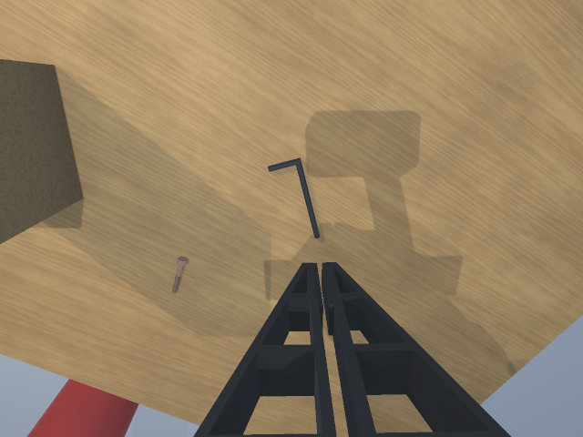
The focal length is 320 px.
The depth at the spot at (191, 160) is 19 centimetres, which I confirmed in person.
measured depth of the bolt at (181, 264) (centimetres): 20.9
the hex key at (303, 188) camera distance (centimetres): 19.5
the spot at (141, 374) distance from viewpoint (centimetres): 25.1
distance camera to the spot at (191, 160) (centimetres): 19
